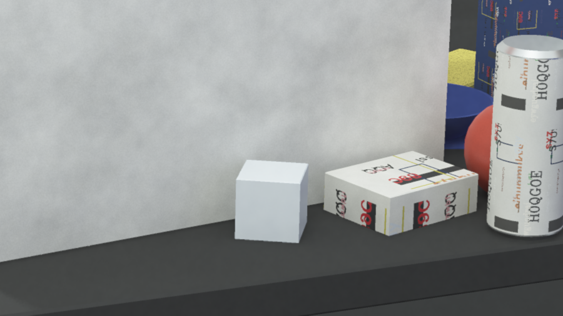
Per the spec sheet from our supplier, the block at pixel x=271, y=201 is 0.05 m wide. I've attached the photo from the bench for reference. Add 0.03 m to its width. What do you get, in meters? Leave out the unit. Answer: 0.08
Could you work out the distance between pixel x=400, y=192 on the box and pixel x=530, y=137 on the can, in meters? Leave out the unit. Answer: 0.1
